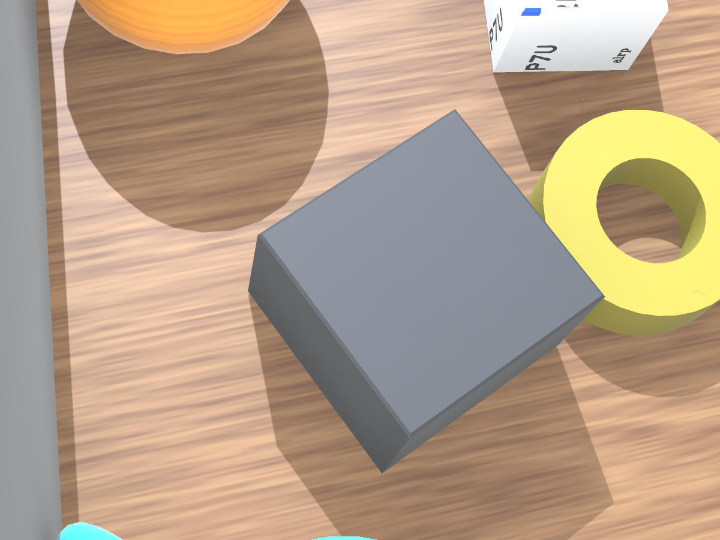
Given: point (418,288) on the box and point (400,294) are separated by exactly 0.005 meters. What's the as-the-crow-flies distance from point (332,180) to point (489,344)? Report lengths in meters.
Approximately 0.086 meters.
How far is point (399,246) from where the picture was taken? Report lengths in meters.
Approximately 0.343 meters.
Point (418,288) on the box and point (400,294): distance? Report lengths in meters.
0.005 meters.
